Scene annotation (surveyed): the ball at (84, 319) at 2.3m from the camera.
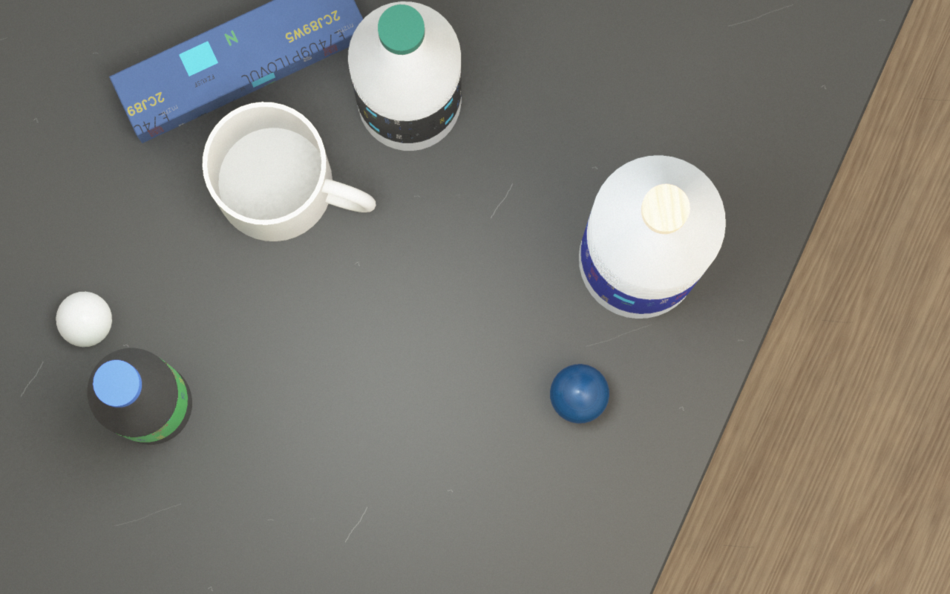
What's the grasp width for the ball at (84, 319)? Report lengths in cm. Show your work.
Distance: about 230.0 cm, as given
Opposite edges: (56, 319), (111, 319)
Size in the image = 111 - 56 = 55 px
Focal length: about 3200 px
Physical size = distance * size in the image / focal length = 230.0 * 55 / 3200 = 4.0 cm
